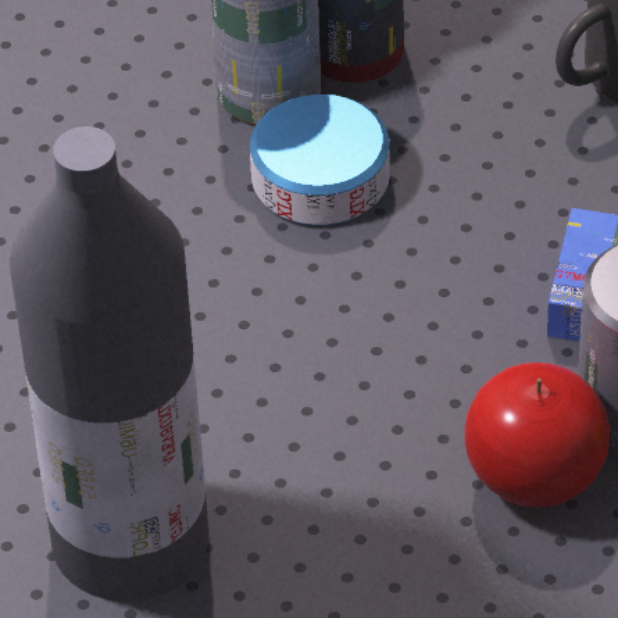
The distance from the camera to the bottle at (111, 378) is 1.57 metres.
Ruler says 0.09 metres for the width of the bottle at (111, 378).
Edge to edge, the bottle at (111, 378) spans 0.09 metres.
